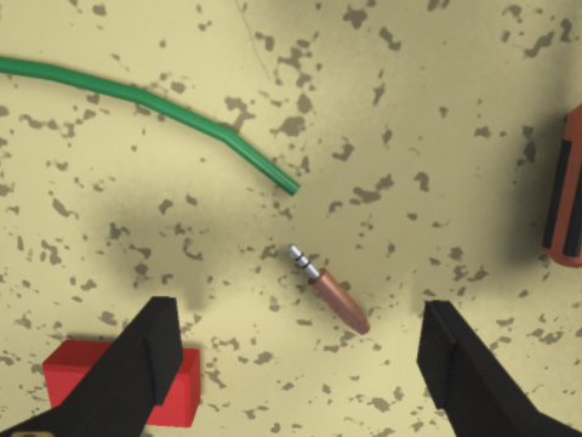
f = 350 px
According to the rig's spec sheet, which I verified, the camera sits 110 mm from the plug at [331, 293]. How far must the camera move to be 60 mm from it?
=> That comes to 50 mm.
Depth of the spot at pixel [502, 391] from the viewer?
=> The camera sees the spot at pixel [502, 391] at a depth of 66 mm.
